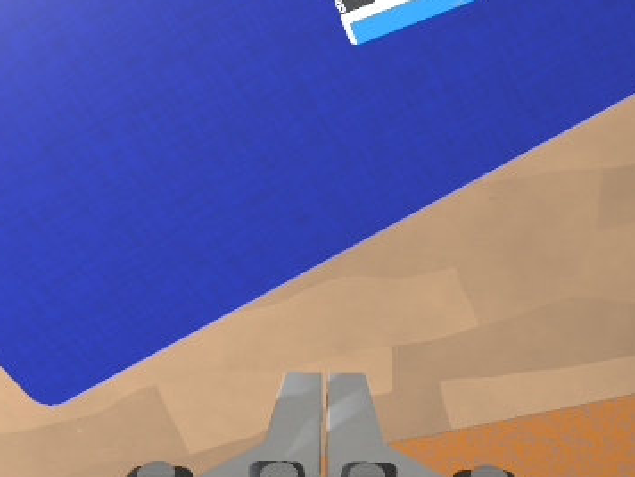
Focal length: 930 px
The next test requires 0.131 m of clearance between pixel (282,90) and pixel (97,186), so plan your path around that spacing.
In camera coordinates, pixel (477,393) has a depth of 0.453 m.
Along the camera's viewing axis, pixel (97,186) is 0.402 m out.
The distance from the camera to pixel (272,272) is 0.421 m.
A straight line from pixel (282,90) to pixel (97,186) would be 0.091 m long.
